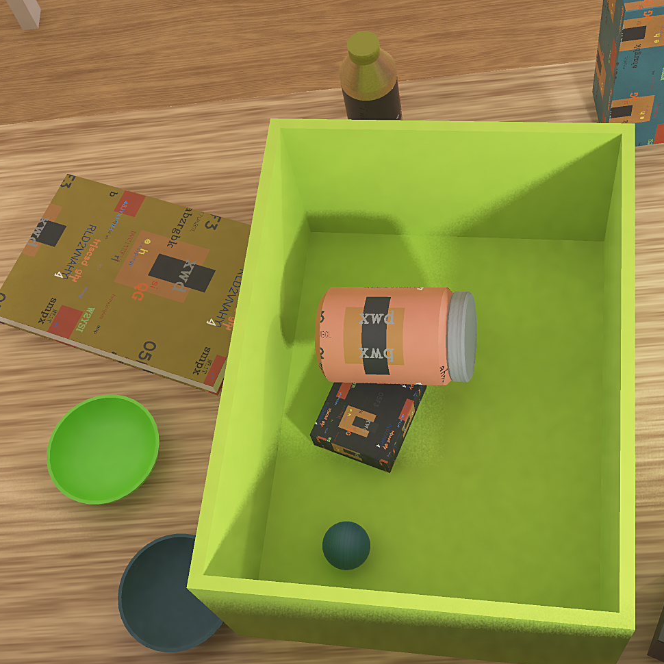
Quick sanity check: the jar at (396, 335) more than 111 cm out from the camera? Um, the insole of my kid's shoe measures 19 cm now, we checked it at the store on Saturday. No
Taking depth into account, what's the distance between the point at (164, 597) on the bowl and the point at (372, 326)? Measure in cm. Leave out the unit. 29
